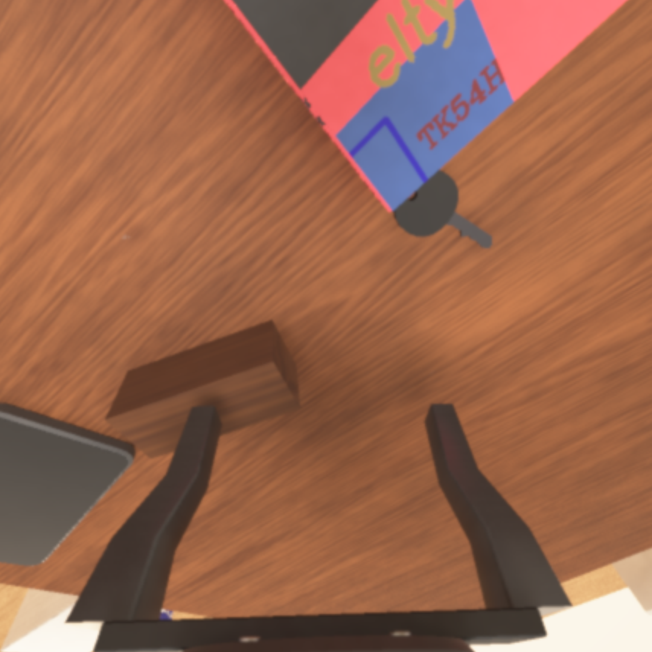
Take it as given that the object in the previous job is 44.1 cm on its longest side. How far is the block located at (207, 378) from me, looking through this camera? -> 14.1 cm
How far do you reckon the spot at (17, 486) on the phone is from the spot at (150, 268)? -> 15.4 cm
